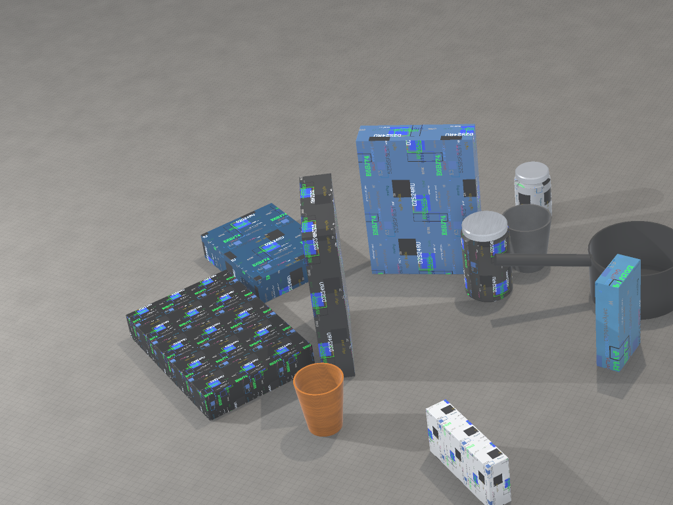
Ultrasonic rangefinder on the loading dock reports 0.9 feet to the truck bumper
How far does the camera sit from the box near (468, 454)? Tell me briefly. 7.3 feet.
